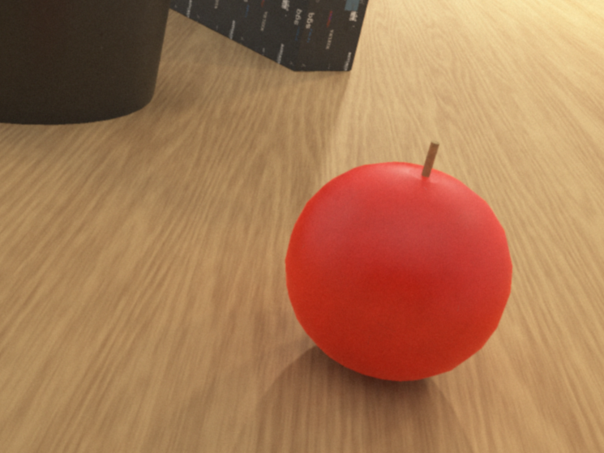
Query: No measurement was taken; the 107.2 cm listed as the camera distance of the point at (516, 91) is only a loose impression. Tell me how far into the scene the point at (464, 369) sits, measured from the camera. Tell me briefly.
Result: Estimated at 26.4 cm.
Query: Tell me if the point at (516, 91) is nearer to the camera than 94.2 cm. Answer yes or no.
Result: Yes.
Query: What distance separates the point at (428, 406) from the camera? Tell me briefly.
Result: Estimated at 24.2 cm.
